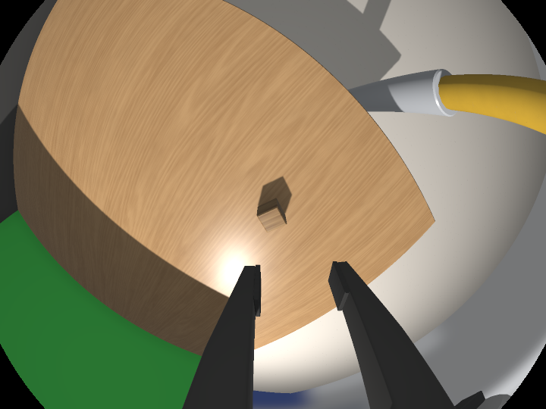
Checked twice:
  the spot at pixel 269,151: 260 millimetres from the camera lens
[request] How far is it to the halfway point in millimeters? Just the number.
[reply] 130
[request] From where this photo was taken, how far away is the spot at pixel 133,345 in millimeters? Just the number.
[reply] 428
